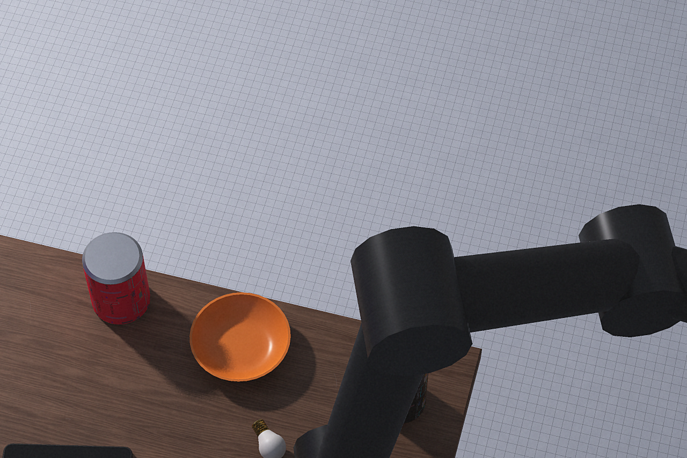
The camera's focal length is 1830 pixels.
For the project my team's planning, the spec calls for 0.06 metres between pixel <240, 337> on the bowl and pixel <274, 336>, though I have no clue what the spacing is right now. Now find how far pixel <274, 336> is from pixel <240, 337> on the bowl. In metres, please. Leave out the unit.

0.04

